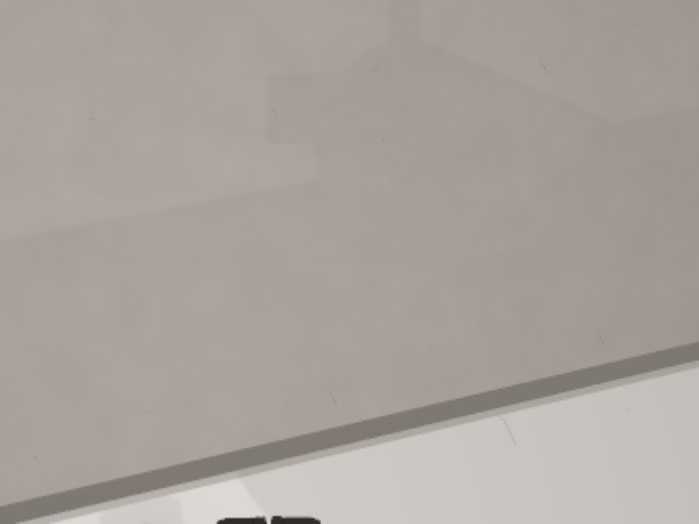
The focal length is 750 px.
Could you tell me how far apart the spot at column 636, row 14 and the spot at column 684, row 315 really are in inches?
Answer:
16.1 inches
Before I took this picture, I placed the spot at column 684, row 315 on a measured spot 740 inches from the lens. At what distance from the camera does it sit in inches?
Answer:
That 740 inches doesn't fit this picture. I'd estimate 40.7 inches.
